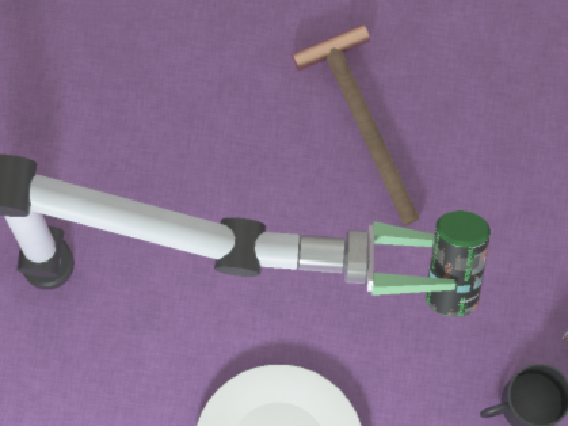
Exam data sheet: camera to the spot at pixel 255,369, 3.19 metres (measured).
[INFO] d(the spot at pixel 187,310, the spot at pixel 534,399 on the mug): 0.58 metres.
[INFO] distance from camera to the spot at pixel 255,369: 3.19 metres.
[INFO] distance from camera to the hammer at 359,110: 3.28 metres.
